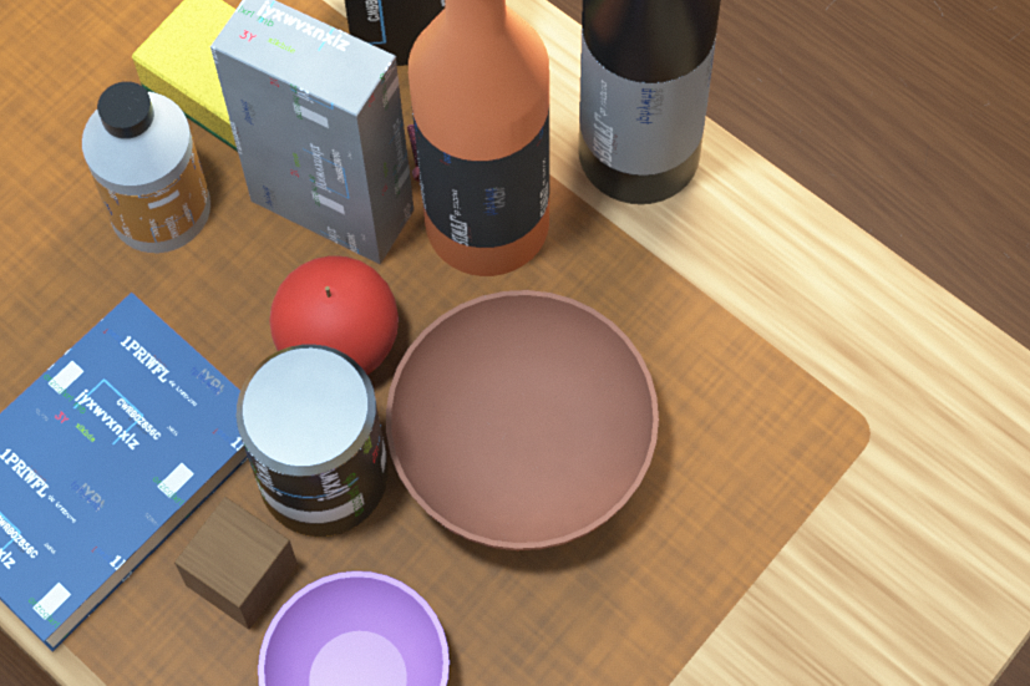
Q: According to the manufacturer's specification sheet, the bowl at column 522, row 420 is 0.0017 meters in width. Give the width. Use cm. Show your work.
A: 0.0017 meters can't be right, so I'll go by the picture.
Distance from the camera ≈ 120.7 cm
Edge pixels: (428, 512), (616, 325)
Size in pixels = √((616 − 428)² + (512 − 325)²) = 265 px
Focal length ≈ 2140 px
Real size = distance from the camera × size in pixels ÷ focal length = 120.7 × 265 ÷ 2140 = 14.9 cm
